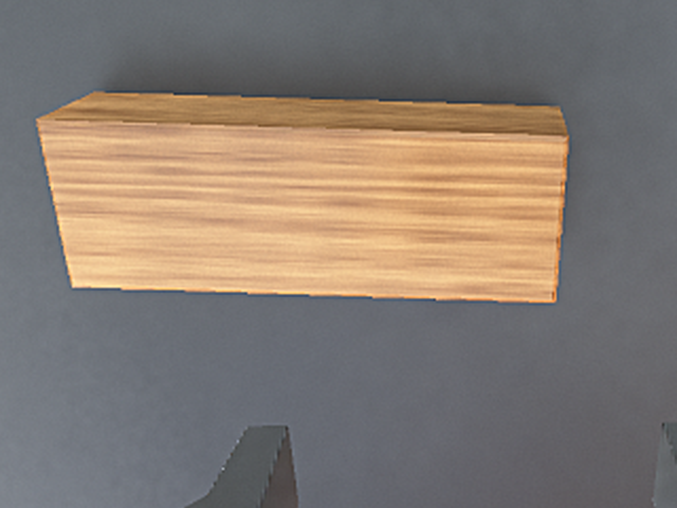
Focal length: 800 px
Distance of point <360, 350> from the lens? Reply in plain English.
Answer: The distance between the lens and point <360, 350> is 274 mm.
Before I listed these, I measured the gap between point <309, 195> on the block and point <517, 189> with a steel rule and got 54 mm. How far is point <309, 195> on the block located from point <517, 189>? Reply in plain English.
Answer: The 3D distance between point <309, 195> on the block and point <517, 189> comes to 54 mm.
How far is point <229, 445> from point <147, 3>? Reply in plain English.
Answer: The Euclidean distance from point <229, 445> to point <147, 3> measures 150 mm.
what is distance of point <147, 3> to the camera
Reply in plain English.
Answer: The camera sees point <147, 3> at a depth of 239 mm.
